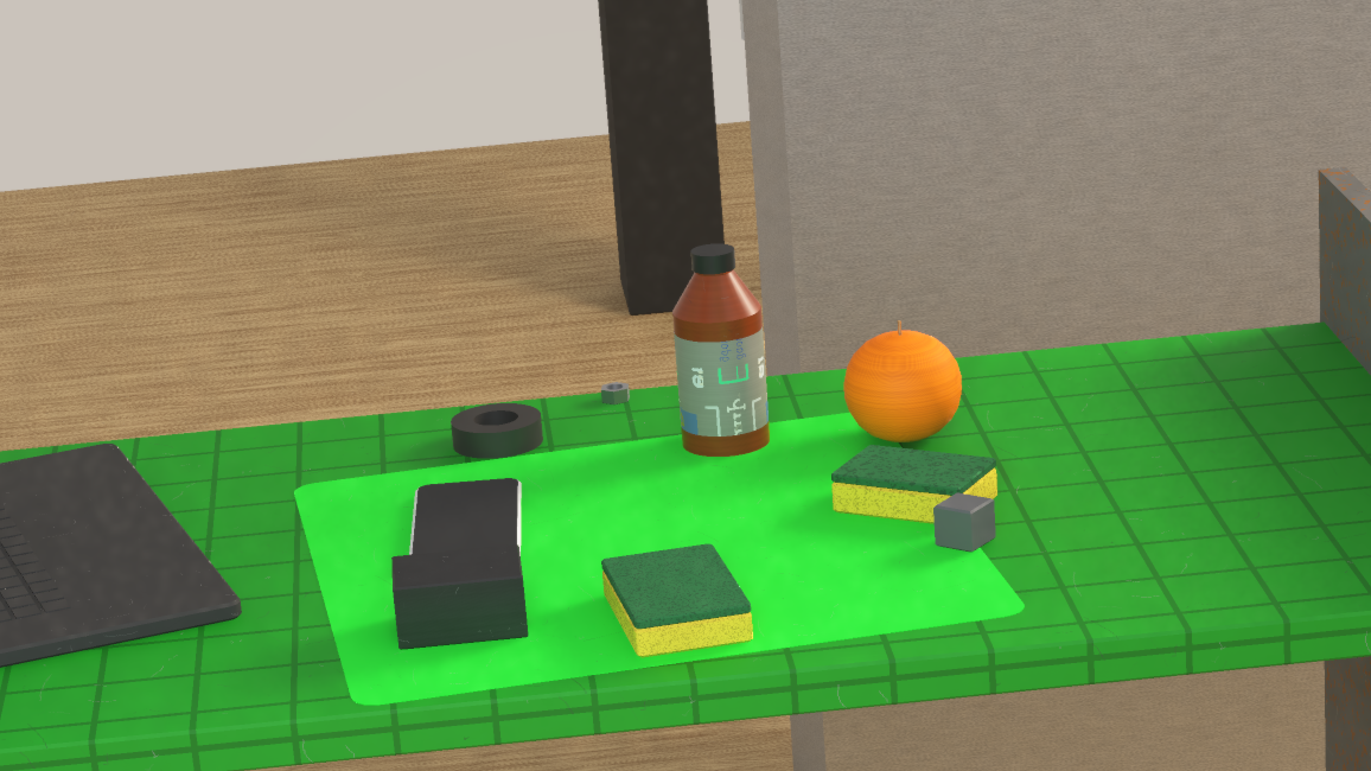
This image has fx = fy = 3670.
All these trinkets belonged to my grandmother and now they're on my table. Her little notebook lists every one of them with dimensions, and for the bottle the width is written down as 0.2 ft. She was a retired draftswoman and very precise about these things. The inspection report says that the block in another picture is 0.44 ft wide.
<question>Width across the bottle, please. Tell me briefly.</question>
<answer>According to the information above, 0.2 ft.</answer>
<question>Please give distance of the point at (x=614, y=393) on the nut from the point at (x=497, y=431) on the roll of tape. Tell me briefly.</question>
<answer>0.4 ft</answer>
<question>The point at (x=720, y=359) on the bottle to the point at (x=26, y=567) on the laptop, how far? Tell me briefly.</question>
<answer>I get 1.6 ft.</answer>
